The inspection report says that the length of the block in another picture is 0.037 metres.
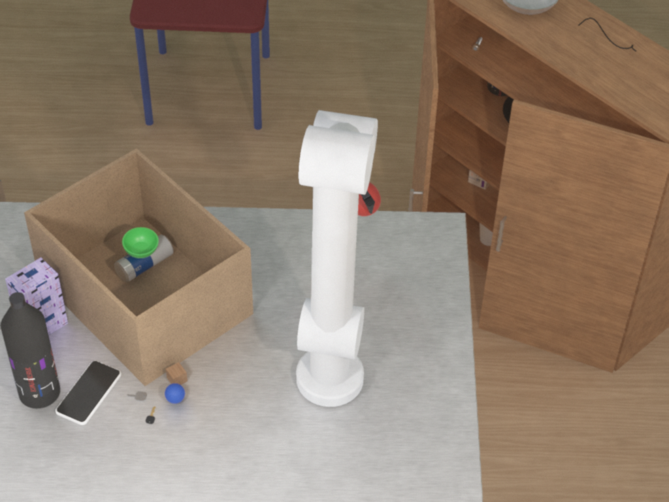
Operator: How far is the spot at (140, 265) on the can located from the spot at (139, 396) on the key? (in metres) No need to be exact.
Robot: 0.3
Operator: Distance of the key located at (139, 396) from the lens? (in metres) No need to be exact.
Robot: 2.9
